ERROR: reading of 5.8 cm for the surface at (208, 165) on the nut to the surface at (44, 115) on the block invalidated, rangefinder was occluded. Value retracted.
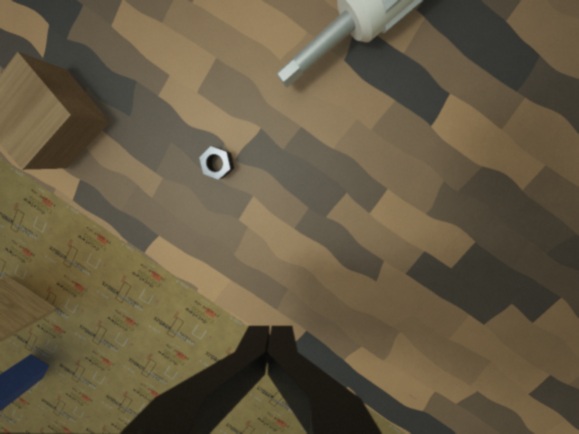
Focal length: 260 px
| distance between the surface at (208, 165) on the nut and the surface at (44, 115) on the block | 8.5 cm |
